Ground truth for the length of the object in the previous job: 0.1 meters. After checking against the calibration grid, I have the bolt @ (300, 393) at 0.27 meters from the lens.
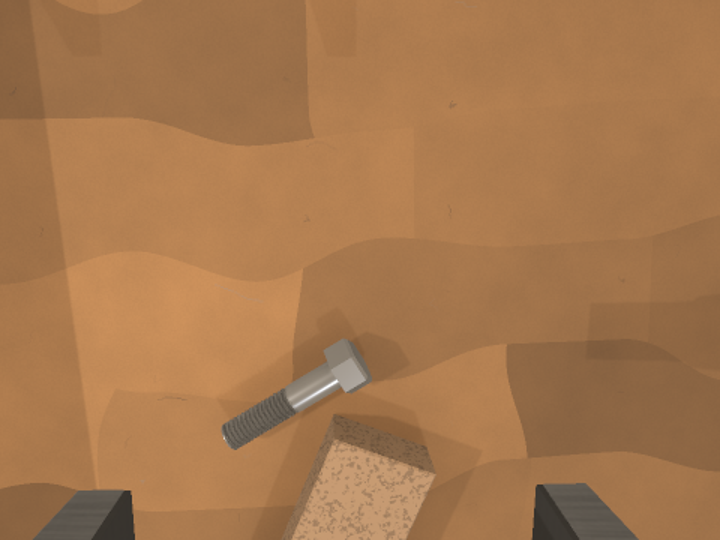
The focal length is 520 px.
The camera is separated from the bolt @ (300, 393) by 0.27 meters.
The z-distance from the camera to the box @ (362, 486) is 0.27 meters.
